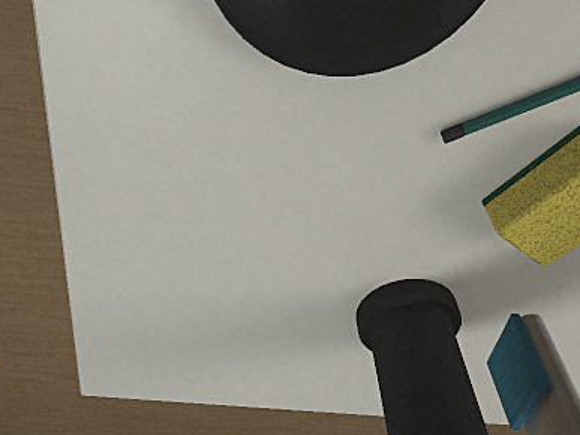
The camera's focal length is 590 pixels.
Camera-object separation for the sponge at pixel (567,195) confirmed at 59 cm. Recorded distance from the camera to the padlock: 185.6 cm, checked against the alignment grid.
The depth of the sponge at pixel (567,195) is 59 cm.
